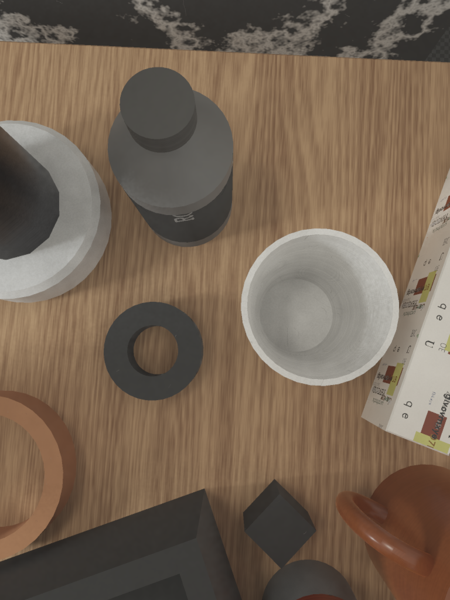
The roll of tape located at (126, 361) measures 0.061 m across.
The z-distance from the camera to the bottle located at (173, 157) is 0.198 m.
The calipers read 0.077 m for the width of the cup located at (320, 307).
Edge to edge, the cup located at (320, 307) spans 0.077 m.
